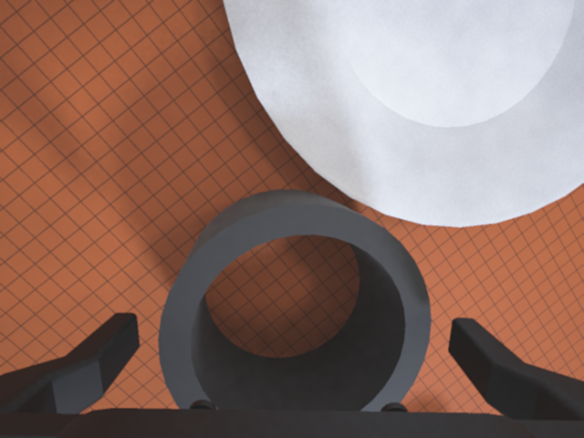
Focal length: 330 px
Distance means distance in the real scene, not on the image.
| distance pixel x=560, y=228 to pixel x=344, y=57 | 15 centimetres |
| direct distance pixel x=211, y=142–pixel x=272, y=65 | 4 centimetres |
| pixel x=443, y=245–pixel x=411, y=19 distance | 11 centimetres |
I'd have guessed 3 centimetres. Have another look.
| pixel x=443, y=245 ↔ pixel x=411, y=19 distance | 11 centimetres |
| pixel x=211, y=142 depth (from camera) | 14 centimetres |
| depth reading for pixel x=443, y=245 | 17 centimetres |
